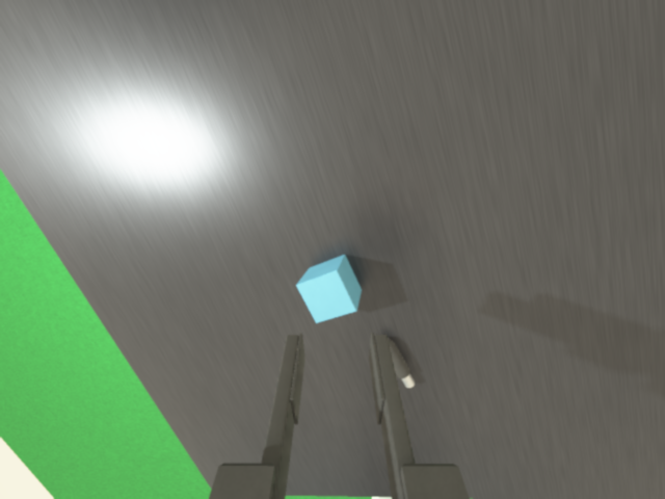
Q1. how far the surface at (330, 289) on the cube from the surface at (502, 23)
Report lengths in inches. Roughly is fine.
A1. 7 inches

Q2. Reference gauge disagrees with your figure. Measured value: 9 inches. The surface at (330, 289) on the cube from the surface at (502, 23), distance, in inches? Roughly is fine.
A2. 9 inches

